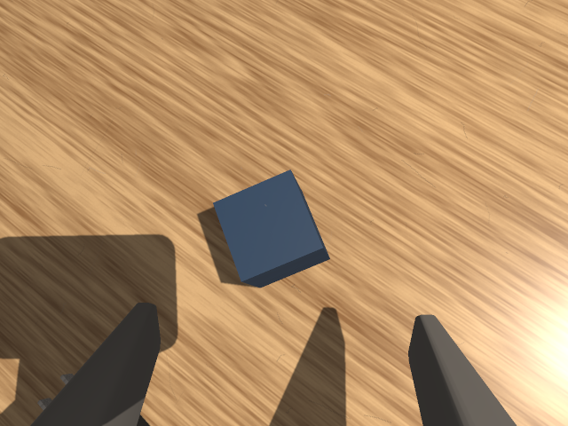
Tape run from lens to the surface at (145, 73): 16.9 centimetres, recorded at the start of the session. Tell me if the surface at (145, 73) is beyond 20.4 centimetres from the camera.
no
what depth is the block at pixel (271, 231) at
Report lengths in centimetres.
12.7
